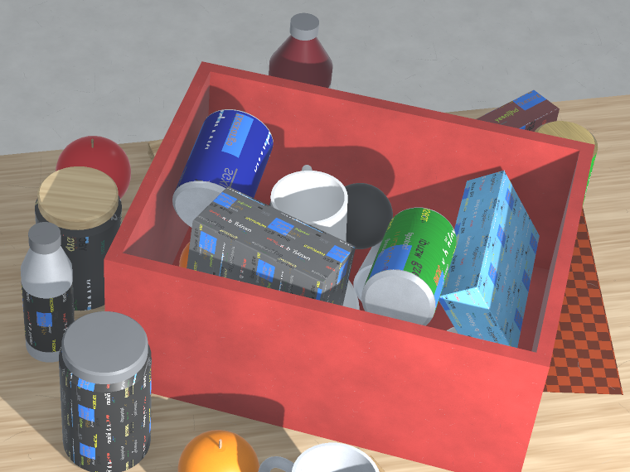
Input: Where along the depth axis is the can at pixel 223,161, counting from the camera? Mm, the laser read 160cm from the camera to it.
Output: 160cm
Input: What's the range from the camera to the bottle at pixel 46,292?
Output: 156cm
